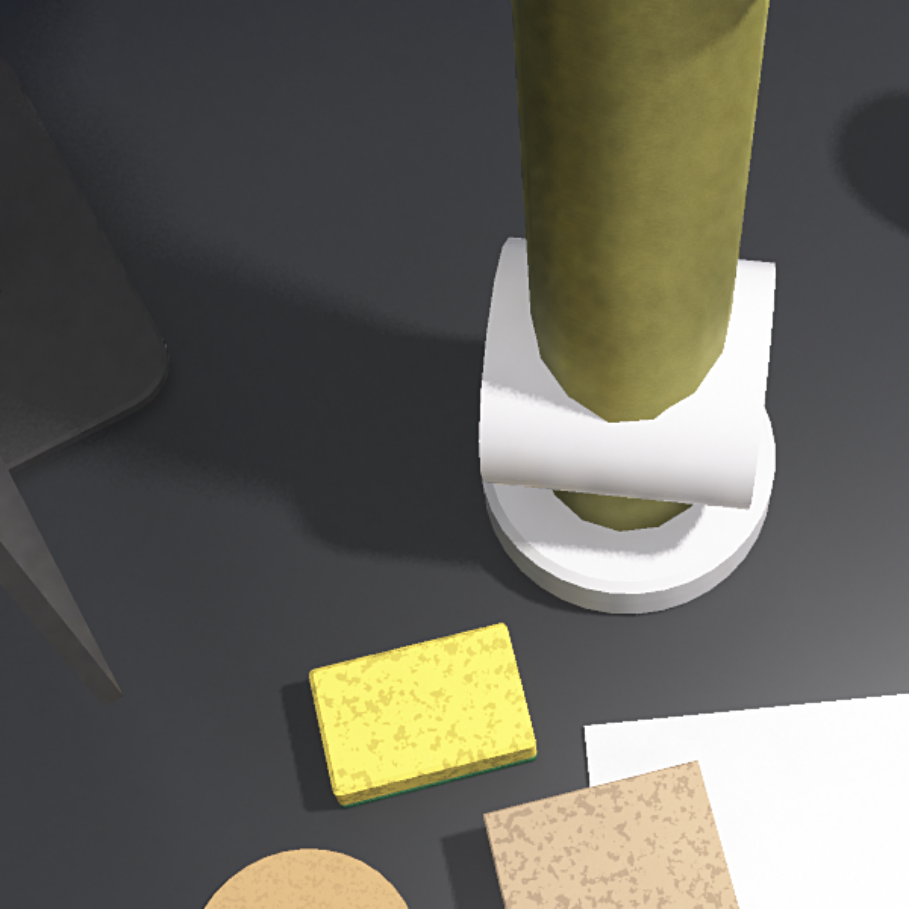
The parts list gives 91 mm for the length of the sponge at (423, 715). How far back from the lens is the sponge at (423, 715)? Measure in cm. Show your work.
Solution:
Real size ≈ 9.1 cm (your figure)
Opposite edges: (323, 740), (522, 691)
Size in the image = sqrt((522 - 323)^2 + (740 - 691)^2) = 205 px
Focal length ≈ 2020 px
Depth = focal length * real size / size in the image = 2020 * 9.1 / 205 = 89.7 cm
